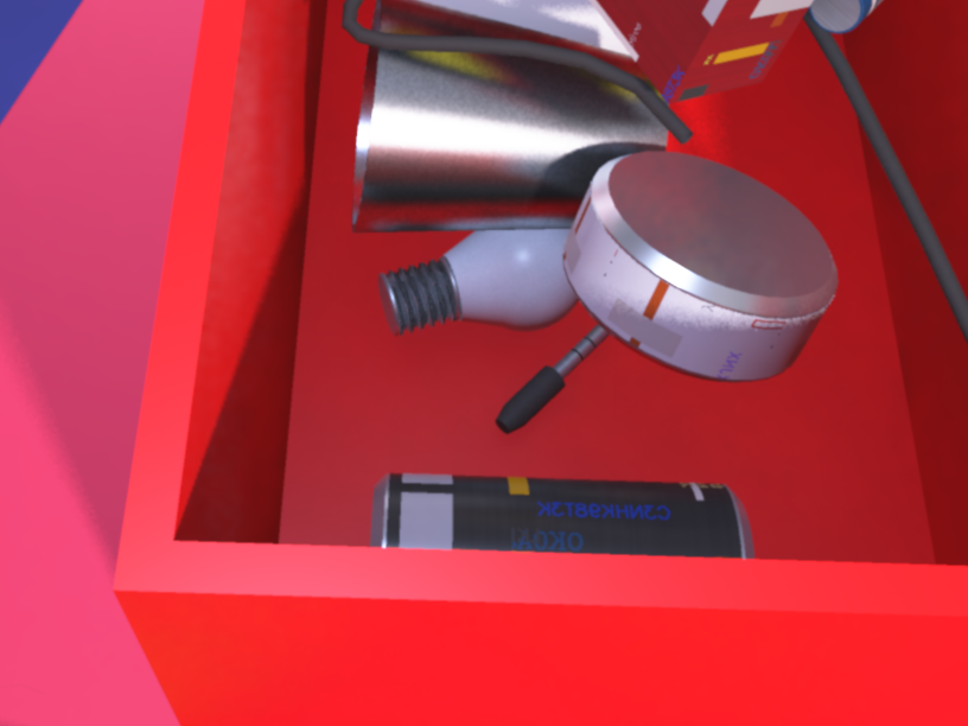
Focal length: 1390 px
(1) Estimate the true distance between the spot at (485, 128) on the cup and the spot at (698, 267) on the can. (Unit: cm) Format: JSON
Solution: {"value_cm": 9.2}
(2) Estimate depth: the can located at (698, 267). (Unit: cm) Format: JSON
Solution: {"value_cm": 41.7}
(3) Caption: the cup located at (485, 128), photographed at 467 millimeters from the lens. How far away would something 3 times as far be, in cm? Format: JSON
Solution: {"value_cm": 140.1}
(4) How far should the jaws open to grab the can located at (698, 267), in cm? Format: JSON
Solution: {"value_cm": 8.1}
